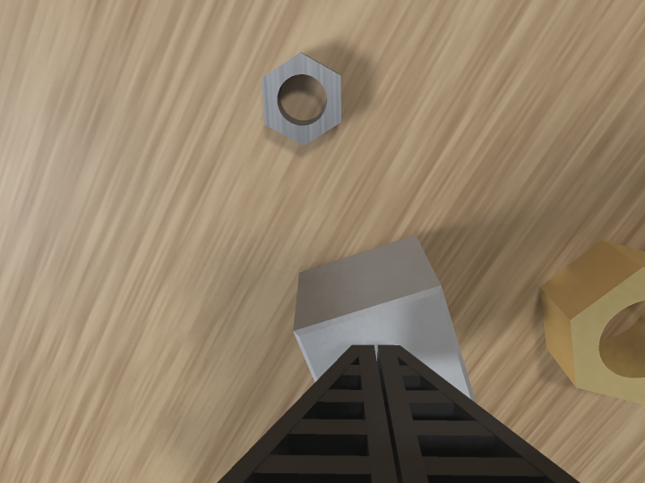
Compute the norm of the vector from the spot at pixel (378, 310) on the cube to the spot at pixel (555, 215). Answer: 6.6 cm.
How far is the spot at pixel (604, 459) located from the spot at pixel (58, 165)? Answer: 20.1 cm.
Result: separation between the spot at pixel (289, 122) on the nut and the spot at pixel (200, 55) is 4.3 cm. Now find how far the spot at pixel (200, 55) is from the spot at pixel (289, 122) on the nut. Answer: 4.3 cm.
